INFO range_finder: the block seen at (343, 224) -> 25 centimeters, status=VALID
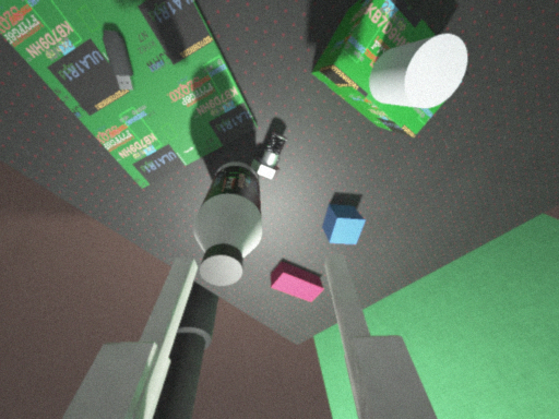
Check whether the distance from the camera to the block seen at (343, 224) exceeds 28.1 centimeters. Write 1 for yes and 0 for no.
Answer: 0
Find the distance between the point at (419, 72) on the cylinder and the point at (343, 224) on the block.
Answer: Straight line: 16.2 centimeters.
